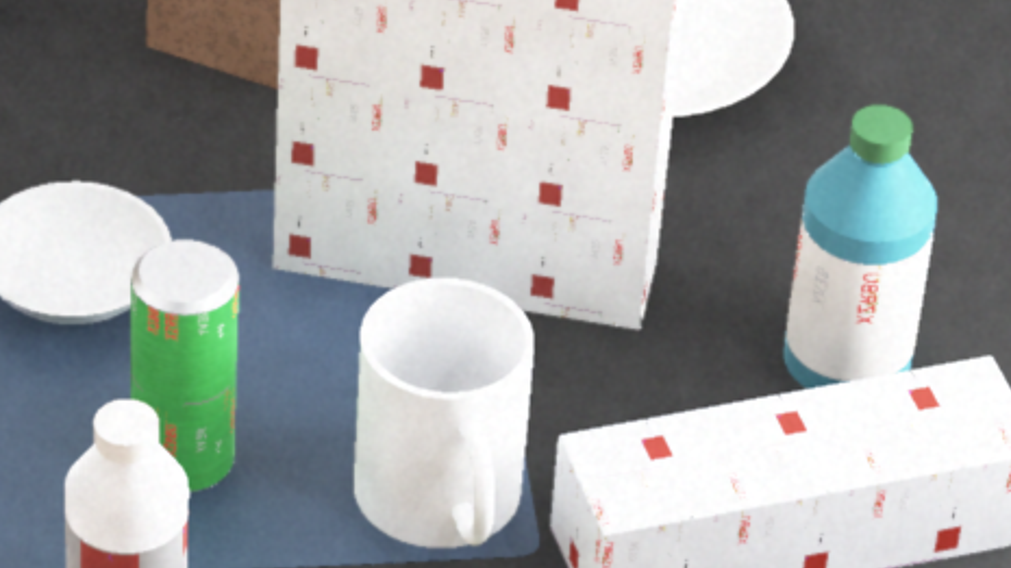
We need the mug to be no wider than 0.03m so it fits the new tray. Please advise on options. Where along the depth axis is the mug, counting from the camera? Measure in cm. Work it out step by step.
Actual span ≈ 8.3 cm
Opposite edges: (357, 408), (524, 418)
Span in the image = sqrt((524 - 357)^2 + (418 - 408)^2) = 167 px
Focal length ≈ 4570 px
Depth = focal length * actual span / span in the image = 4570 * 8.3 / 167 = 227.1 cm
